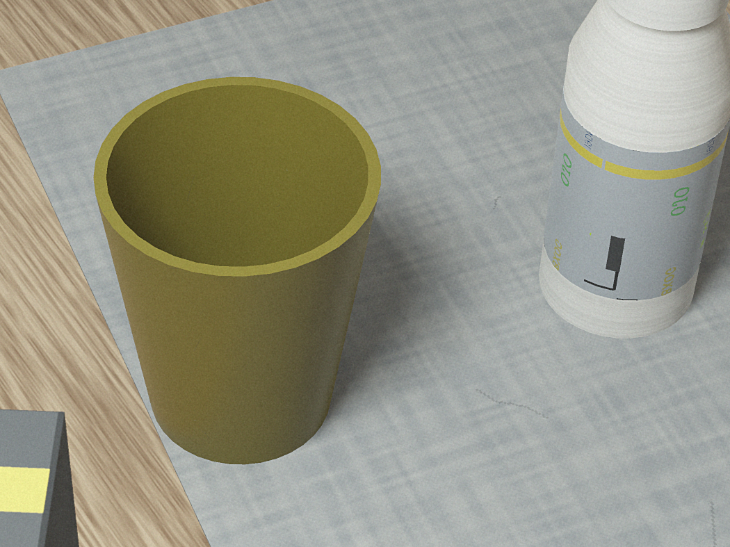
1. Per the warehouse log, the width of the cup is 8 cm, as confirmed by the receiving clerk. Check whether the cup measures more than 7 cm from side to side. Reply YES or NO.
YES
